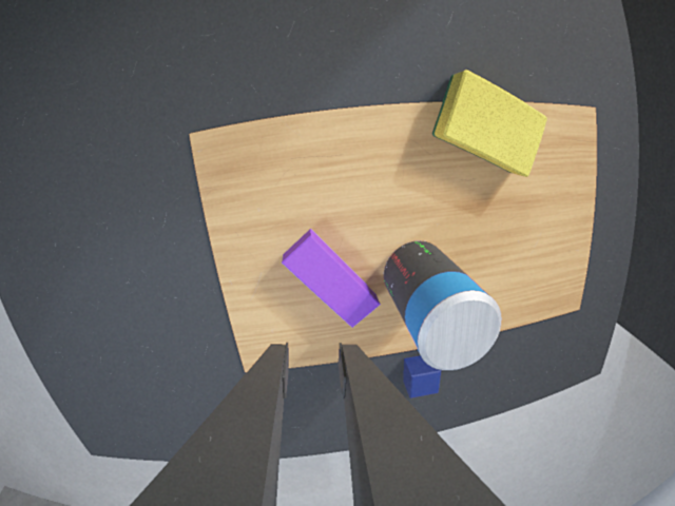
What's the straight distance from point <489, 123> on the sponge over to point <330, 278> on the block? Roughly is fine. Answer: Estimated: 20 cm.
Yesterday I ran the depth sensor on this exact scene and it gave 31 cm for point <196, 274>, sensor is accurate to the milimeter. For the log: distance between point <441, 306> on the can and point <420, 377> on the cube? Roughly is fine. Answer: I get 16 cm.
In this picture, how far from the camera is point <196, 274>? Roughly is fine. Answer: 31 cm, as you mentioned.
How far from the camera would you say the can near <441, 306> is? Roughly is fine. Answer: The depth is 21 cm.
